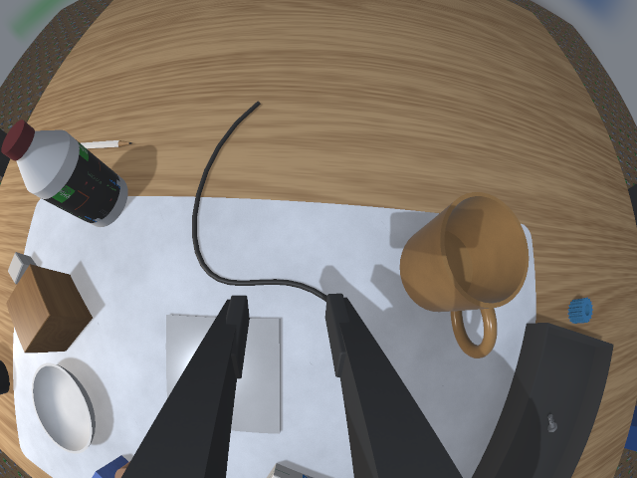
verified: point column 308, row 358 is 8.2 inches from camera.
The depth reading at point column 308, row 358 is 8.2 inches.
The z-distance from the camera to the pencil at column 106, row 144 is 9.8 inches.
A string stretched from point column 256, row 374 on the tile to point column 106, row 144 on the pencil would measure 11.9 inches.
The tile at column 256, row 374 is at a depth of 7.8 inches.
